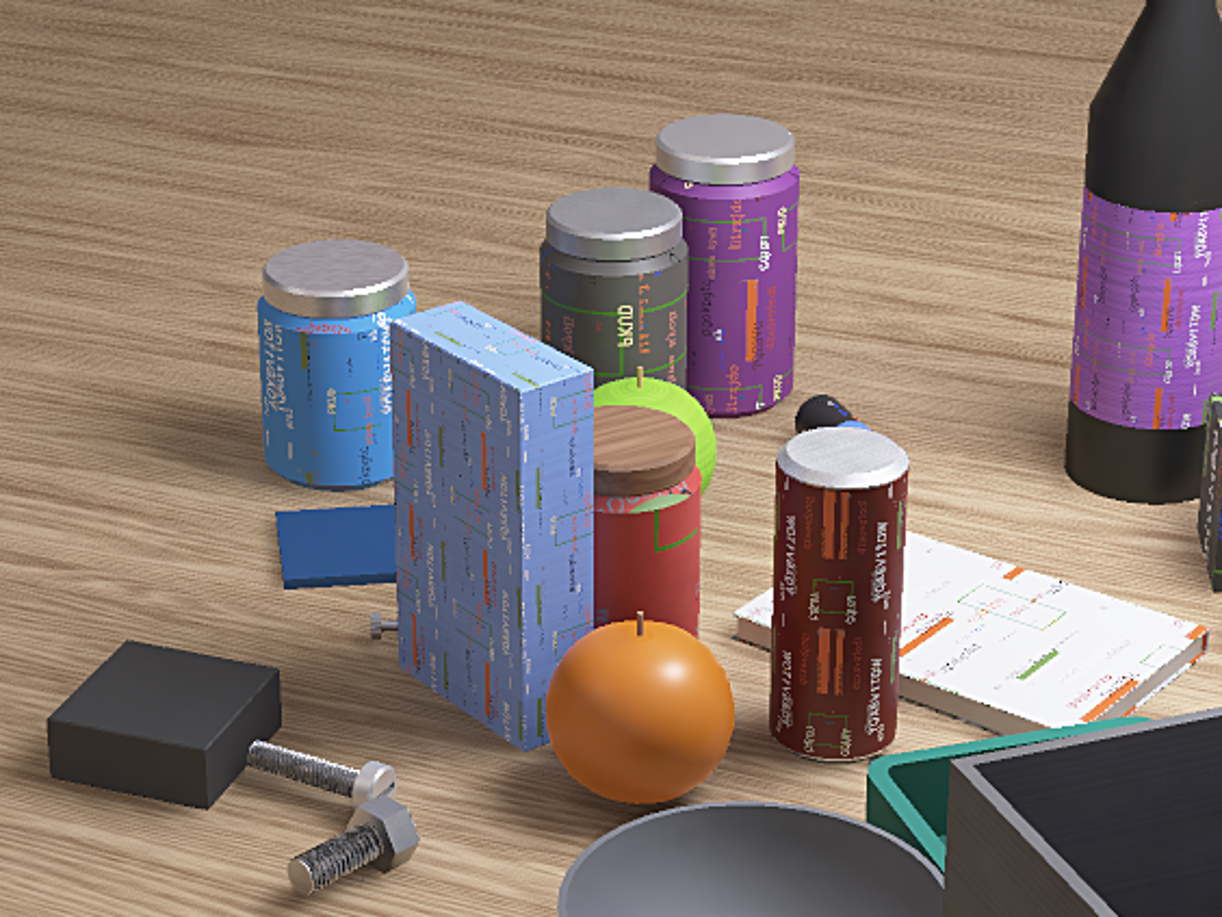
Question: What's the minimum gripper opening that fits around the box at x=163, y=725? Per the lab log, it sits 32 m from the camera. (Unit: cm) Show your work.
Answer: 32 m can't be right, so I'll go by the picture.
Distance from the camera ~ 132.3 cm
Edges: (62, 705), (254, 741)
Size in pixels = sqrt((254 - 62)**2 + (741 - 705)**2) = 195 px
Focal length ~ 3170 px
Real size = distance from the camera * size in pixels / focal length = 132.3 * 195 / 3170 = 8.1 cm
